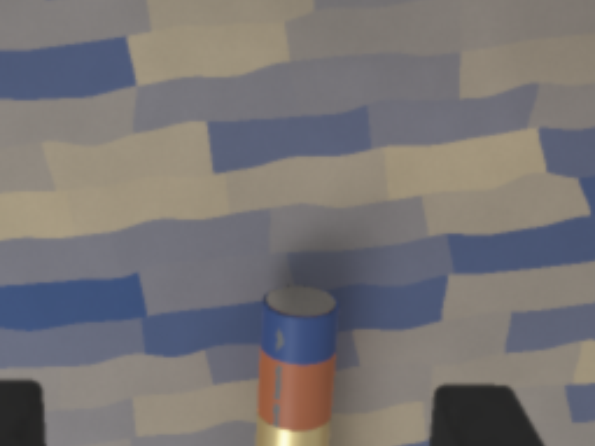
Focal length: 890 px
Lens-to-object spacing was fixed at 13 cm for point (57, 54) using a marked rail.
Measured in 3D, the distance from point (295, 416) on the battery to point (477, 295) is 4 cm.
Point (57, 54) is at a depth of 13 cm.
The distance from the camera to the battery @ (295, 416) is 14 cm.
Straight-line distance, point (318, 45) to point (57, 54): 4 cm.
